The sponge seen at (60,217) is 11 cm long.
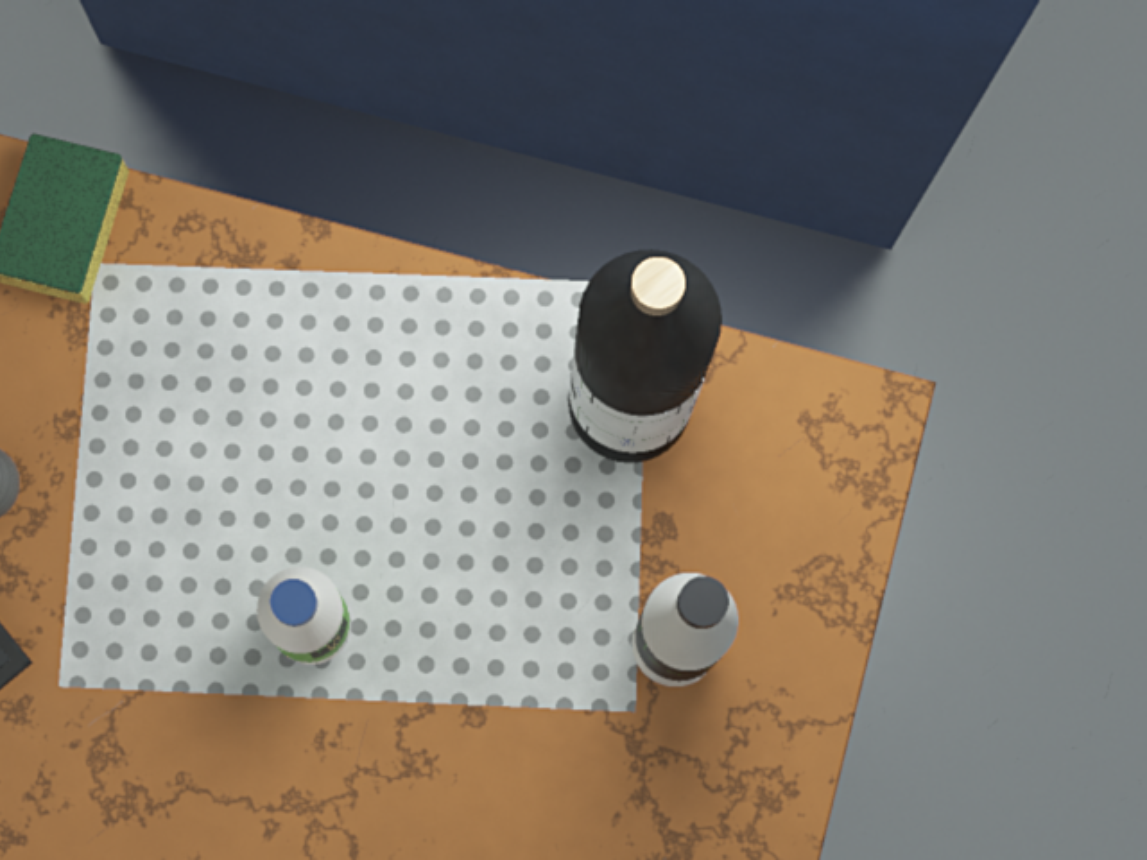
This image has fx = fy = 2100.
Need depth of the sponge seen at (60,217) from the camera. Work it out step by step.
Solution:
Actual size ≈ 11.0 cm (given)
Edges: (36, 291), (81, 145)
Size in the image = √((81 - 36)² + (291 - 145)²) = 153 px
Distance = focal length × actual size / size in the image = 2100 × 11.0 / 153 = 151.0 cm
